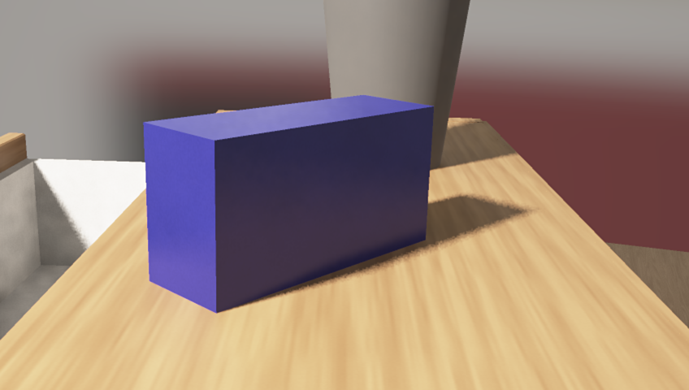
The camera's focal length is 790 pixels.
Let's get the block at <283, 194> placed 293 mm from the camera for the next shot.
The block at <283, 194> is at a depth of 244 mm.
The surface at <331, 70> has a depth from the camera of 414 mm.
